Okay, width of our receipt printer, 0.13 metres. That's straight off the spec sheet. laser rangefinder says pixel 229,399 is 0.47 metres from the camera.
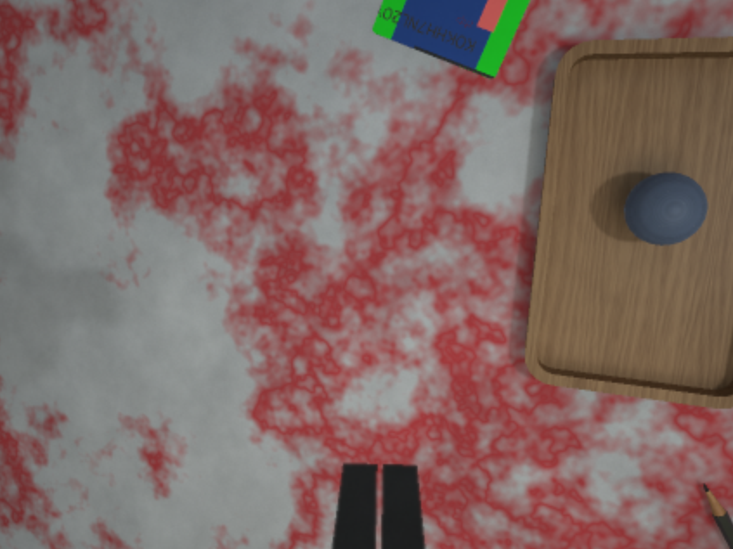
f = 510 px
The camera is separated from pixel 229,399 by 0.47 metres.
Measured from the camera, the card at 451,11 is 0.369 metres away.
